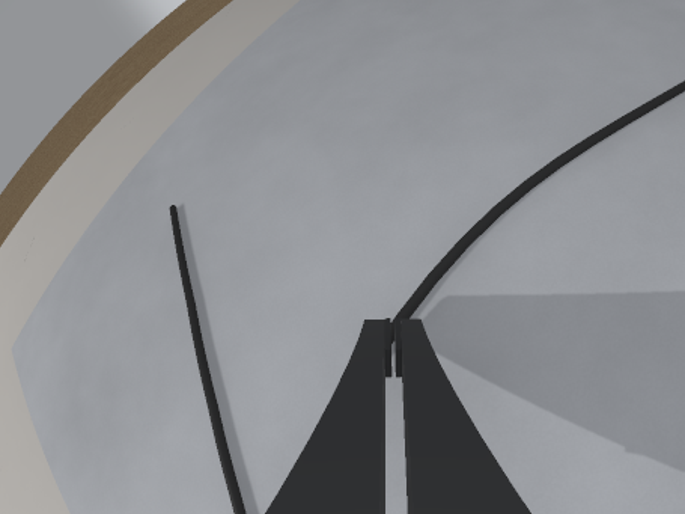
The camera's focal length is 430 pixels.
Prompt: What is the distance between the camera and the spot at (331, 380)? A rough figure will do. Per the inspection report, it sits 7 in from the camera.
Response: 7 in

